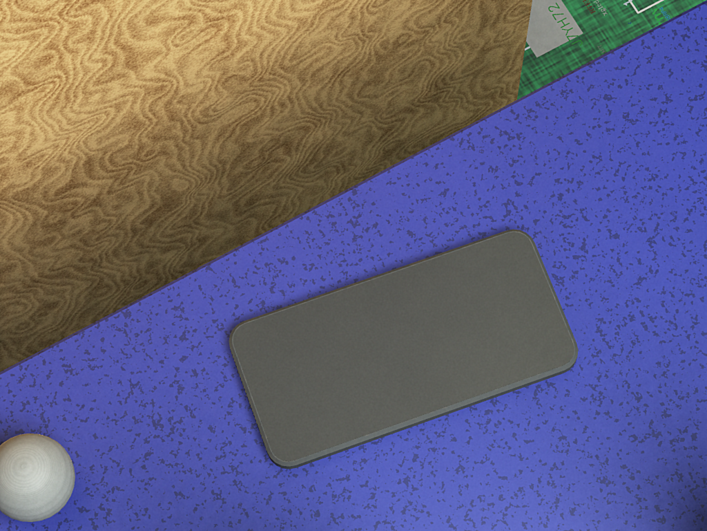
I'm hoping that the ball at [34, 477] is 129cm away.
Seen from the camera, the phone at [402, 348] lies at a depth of 99.3cm.
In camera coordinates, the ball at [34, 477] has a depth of 94.2cm.
